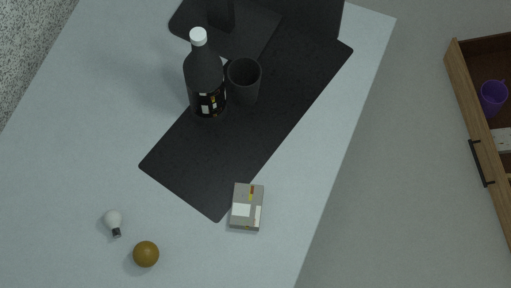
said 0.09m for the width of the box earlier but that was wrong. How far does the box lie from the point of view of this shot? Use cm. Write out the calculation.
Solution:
Physical size ~ 5.9 cm
Edges: (231, 204), (261, 208)
Apparent size = sqrt((261 - 231)**2 + (208 - 204)**2) = 30 px
Focal length ~ 740 px
Distance from the camera = focal length * physical size / apparent size = 740 * 5.9 / 30 = 145.5 cm
